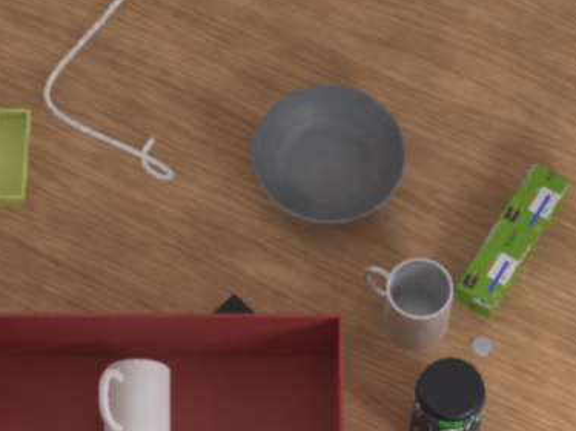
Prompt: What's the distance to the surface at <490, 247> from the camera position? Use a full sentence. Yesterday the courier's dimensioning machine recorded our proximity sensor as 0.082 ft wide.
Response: The z-distance from the camera to the surface at <490, 247> is 12.1 ft.

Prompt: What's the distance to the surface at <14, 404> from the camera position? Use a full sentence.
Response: Along the camera's viewing axis, the surface at <14, 404> is 11.9 ft out.

